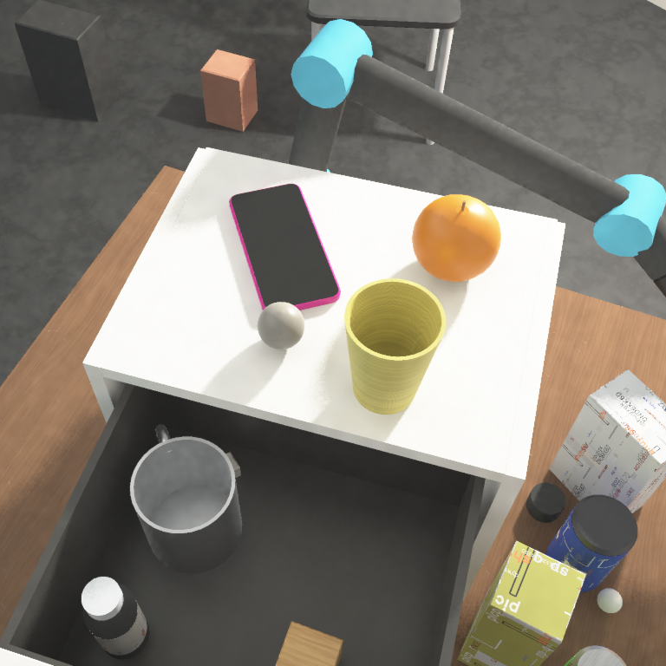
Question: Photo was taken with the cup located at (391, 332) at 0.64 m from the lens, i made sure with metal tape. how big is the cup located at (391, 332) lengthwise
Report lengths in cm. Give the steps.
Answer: Depth ≈ 64.0 cm (your figure)
Endpoints: (390, 279), (406, 408)
Apparent span = √((406 − 390)² + (408 − 279)²) = 130 px
Focal length ≈ 830 px
Real span = depth × apparent span / focal length = 64.0 × 130 / 830 = 10.0 cm
